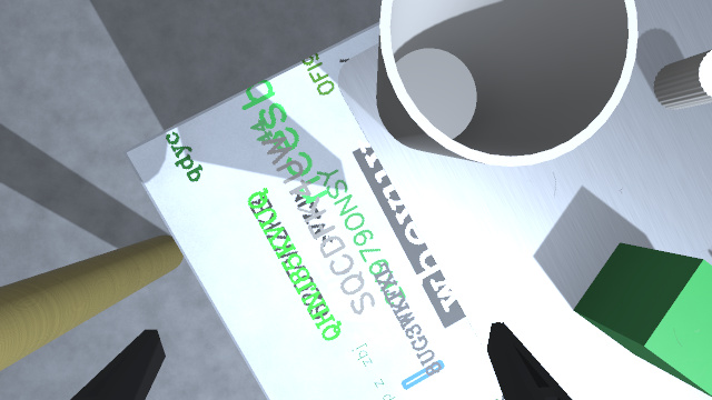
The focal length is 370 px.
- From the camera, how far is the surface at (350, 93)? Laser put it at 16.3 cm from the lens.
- 16.3 cm.
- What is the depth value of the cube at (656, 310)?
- 14.2 cm.
